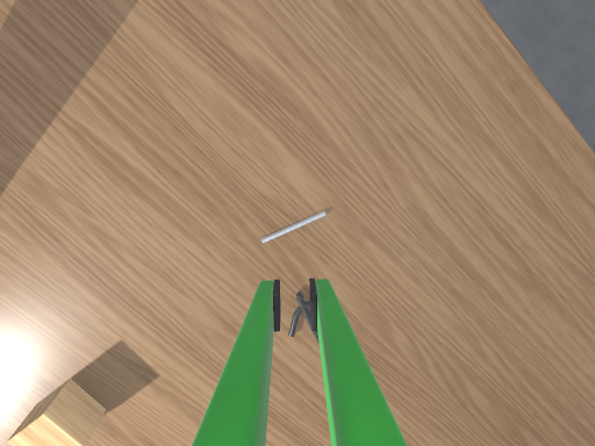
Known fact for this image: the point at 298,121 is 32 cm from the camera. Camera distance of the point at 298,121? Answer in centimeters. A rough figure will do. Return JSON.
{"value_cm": 32}
